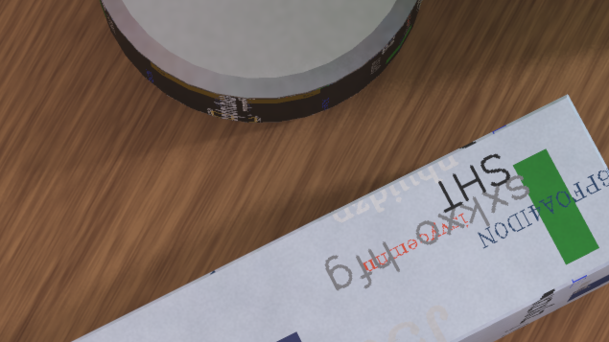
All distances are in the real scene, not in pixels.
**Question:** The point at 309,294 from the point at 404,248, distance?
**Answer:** 1 inch

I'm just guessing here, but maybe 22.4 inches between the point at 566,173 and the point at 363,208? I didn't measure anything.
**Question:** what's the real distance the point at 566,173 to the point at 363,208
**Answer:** 1.9 inches

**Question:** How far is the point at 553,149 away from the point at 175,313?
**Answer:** 3.8 inches

